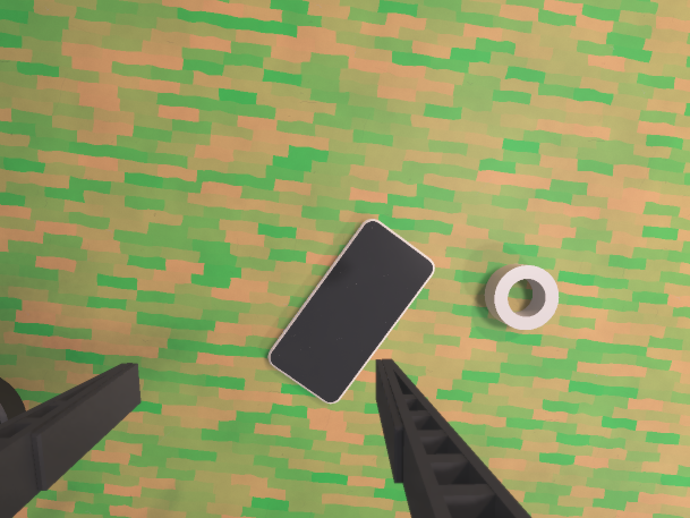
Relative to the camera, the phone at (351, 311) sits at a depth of 30.2cm.
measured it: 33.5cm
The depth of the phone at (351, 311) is 33.5cm.
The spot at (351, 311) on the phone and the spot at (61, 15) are 37.3cm apart.
